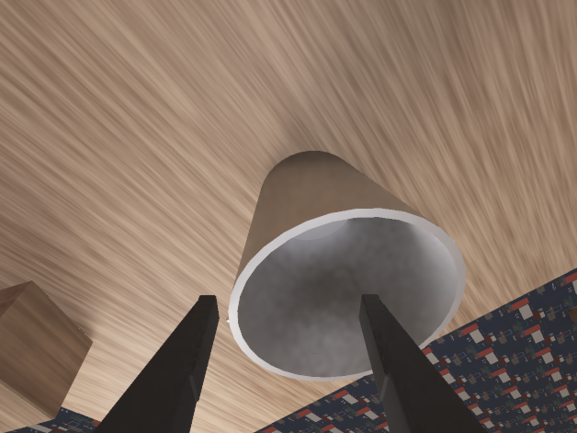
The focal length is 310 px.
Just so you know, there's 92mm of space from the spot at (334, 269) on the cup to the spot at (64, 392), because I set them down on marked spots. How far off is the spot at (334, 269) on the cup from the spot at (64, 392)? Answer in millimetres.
92mm

